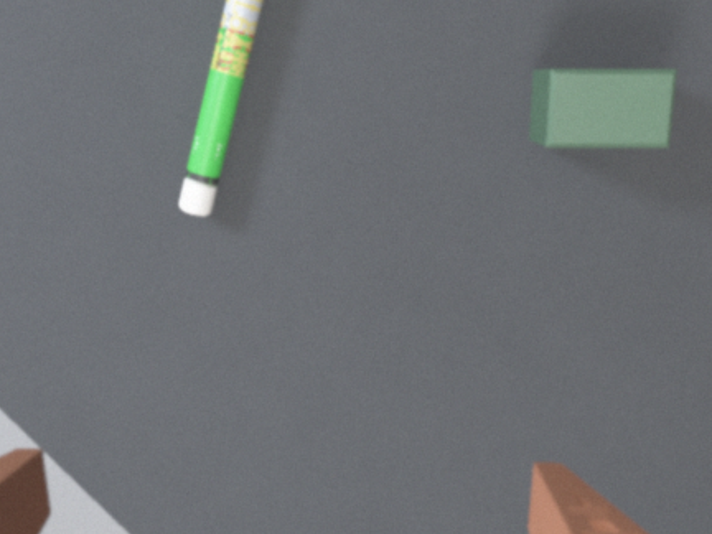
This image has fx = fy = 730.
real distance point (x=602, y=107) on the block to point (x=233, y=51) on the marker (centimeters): 11.9
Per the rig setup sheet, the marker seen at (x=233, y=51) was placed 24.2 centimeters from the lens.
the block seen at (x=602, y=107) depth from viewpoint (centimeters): 22.1
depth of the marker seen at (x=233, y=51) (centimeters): 24.2
